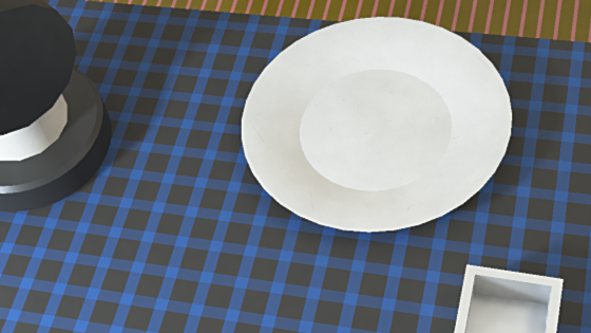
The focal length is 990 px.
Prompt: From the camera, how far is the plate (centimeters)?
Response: 83.1

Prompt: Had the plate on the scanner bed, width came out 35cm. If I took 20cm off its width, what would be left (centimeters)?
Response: 15

